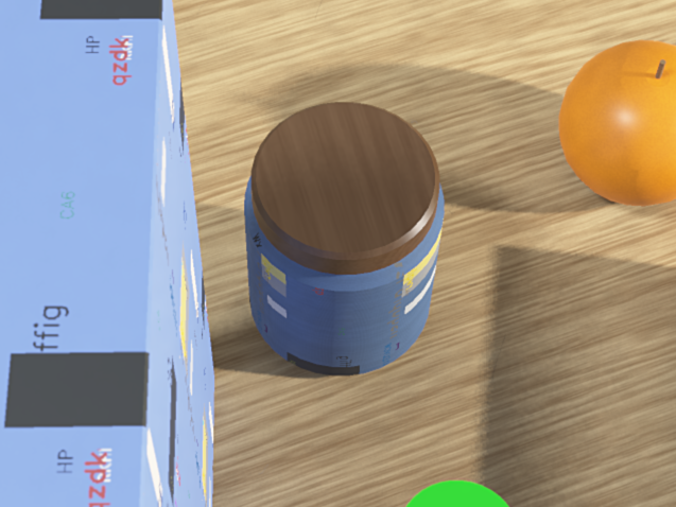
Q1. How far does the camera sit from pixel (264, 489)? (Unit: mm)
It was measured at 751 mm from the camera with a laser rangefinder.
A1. 751 millimeters

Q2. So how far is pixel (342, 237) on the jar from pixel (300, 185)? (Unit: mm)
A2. about 34 millimeters

